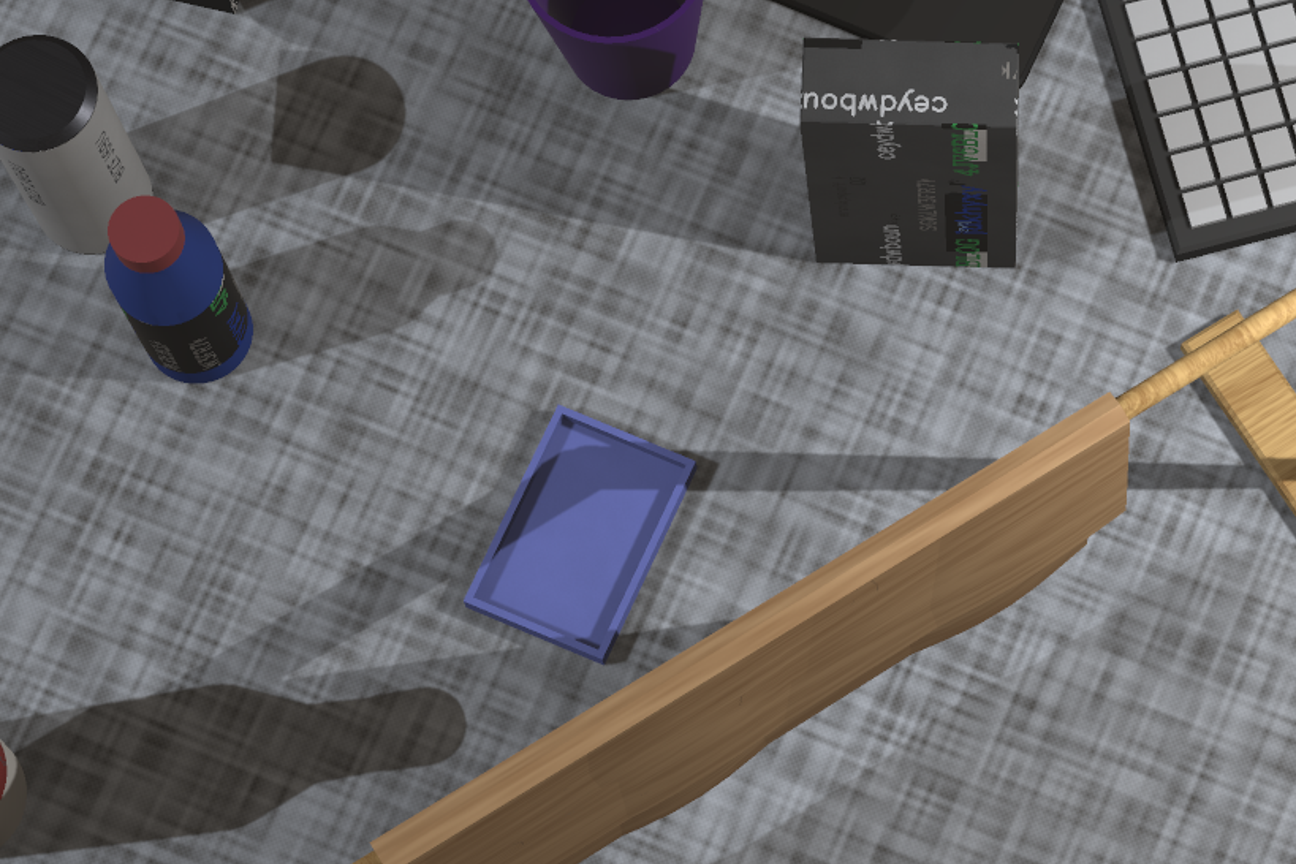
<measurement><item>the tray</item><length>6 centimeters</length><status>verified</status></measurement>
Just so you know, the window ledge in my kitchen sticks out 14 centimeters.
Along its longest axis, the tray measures 6 centimeters.
